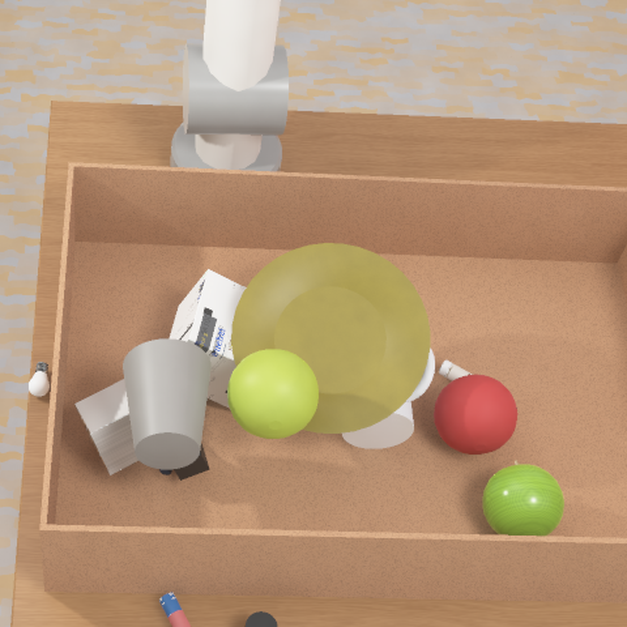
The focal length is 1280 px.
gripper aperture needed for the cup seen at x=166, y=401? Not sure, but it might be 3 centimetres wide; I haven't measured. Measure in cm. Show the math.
Depth ≈ 109.7 cm
Edge pixels: (126, 399), (204, 408)
Apparent size = √((204 - 126)² + (408 - 399)²) = 79 px
Actual size = depth × apparent size / focal length = 109.7 × 79 / 1280 = 6.8 cm
